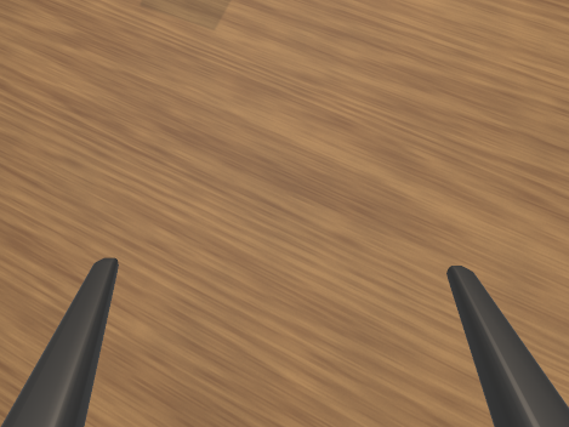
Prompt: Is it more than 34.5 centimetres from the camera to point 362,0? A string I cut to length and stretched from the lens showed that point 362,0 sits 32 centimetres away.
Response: No

